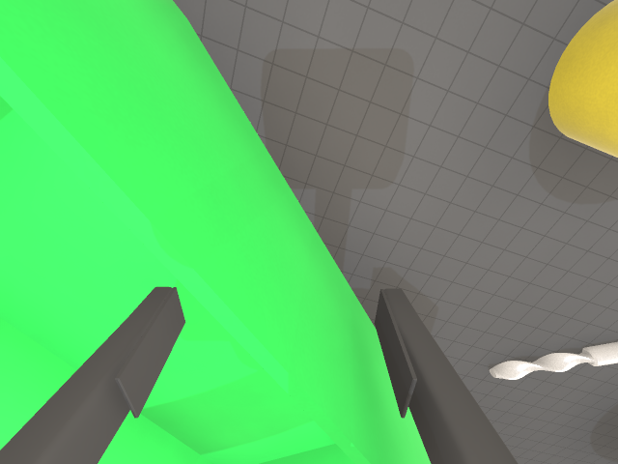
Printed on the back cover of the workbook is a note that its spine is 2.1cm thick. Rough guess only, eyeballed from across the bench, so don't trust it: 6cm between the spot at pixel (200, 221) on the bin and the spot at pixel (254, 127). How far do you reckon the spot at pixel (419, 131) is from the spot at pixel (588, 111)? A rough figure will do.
roughly 5cm
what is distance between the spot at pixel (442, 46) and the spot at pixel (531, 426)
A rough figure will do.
roughly 26cm
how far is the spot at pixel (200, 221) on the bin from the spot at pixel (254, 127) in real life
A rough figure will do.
roughly 7cm
